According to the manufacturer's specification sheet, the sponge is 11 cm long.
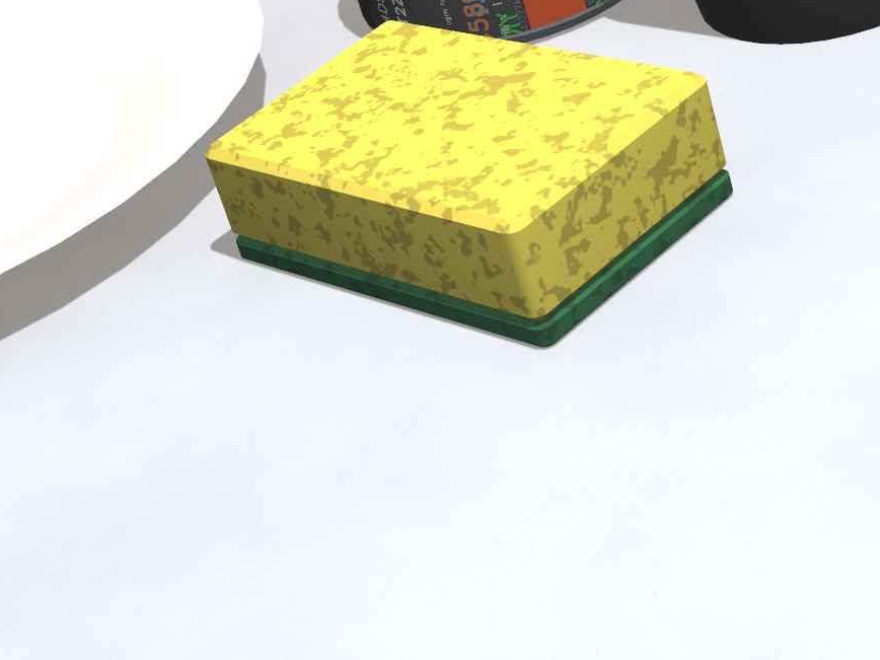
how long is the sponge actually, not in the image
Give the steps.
Real span ≈ 11.0 cm (from the question)
So the length is 11.0 cm.
